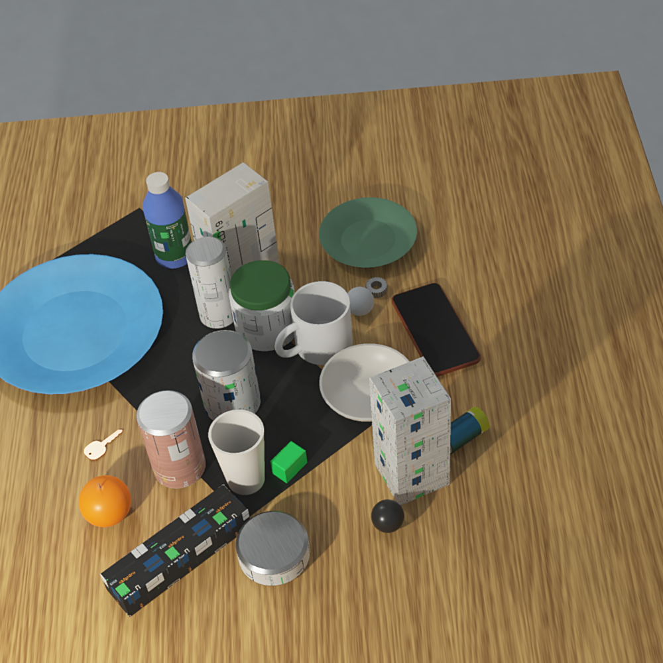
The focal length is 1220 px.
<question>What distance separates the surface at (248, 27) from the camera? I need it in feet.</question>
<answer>approximately 11.4 ft</answer>
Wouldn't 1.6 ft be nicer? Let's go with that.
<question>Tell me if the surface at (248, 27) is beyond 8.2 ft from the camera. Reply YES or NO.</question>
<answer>YES</answer>
